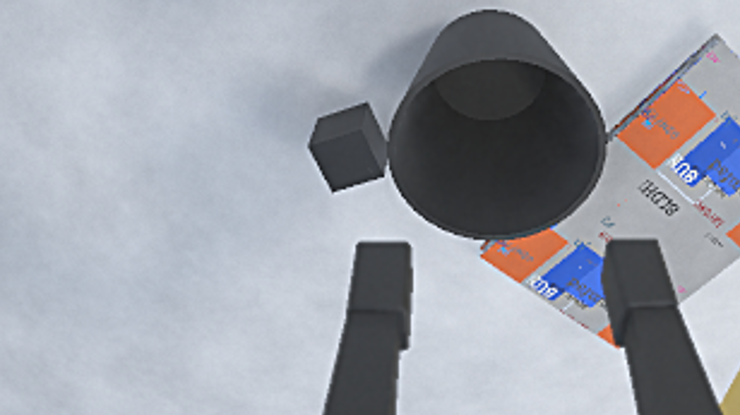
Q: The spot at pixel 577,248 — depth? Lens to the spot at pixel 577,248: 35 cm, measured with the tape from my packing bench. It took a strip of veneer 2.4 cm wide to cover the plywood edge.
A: The camera is 35 cm from the spot at pixel 577,248.
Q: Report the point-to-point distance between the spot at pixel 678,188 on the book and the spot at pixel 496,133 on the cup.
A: It comes to 9.7 cm.
